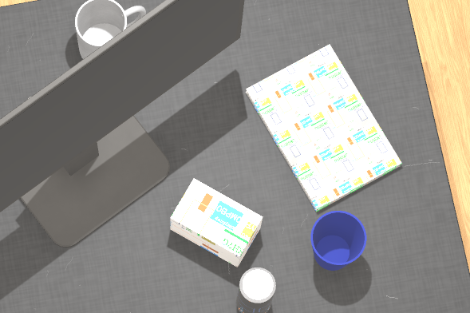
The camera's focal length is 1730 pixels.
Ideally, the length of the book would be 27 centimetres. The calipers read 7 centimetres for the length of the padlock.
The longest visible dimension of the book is 22 centimetres.
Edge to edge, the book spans 15 centimetres.
